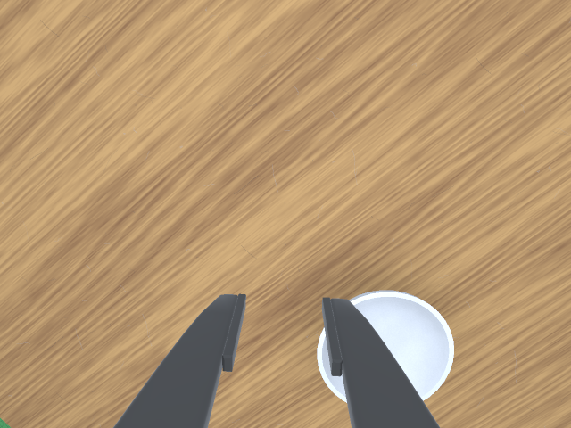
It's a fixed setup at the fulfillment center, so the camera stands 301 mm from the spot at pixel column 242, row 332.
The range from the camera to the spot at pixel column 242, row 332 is 301 mm.
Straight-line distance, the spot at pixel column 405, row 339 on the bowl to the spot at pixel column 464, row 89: 154 mm.
